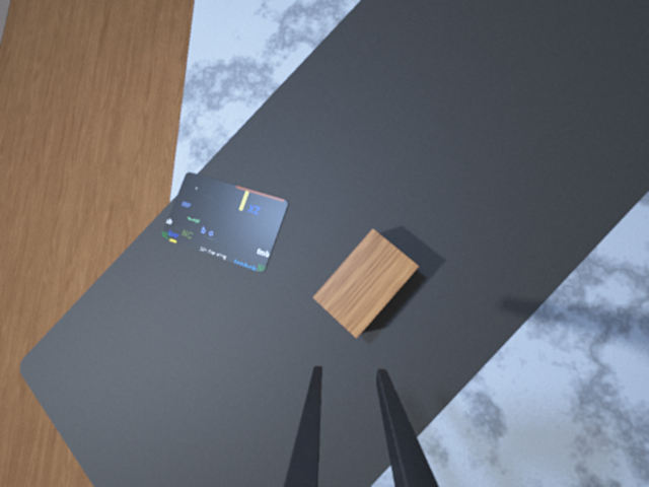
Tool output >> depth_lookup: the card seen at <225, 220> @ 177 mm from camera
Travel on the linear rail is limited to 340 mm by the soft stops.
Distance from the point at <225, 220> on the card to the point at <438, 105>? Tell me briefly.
I get 128 mm.
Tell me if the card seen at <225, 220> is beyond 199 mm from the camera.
Nope
